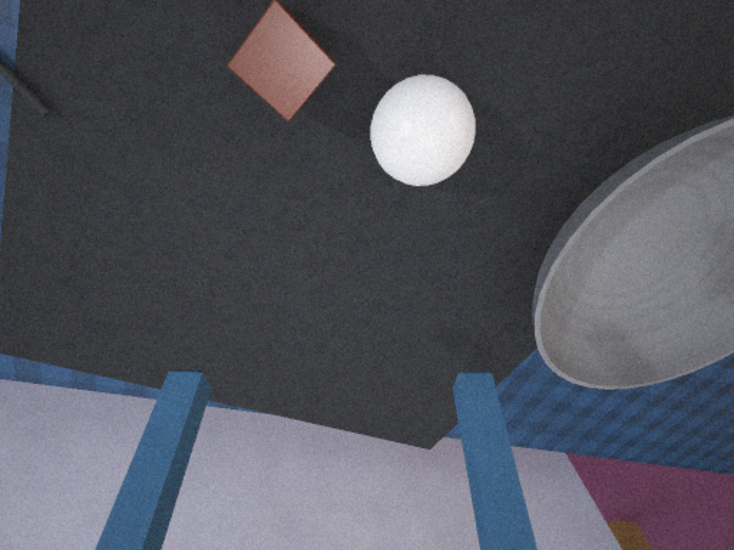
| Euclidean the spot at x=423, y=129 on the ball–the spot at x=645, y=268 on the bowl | 19.4 centimeters |
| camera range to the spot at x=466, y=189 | 19.5 centimeters |
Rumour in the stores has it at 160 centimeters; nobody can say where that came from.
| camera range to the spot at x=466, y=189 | 19.5 centimeters |
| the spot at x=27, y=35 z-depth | 13.8 centimeters |
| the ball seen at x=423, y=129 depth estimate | 13.5 centimeters |
